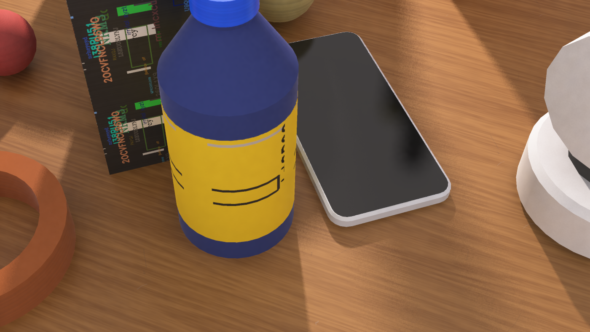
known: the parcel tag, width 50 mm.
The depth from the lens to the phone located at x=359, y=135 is 460 mm.
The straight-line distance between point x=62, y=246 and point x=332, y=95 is 194 mm.
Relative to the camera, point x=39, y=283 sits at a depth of 379 mm.
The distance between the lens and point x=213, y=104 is 326 mm.
